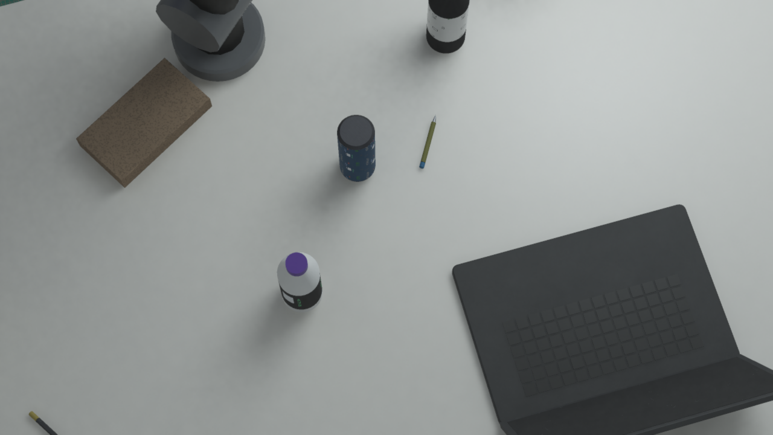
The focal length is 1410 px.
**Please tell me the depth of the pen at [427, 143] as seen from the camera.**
About 6.9 ft.

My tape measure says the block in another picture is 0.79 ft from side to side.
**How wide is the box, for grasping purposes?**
About 0.3 ft.

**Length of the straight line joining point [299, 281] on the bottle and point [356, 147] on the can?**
About 0.7 ft.

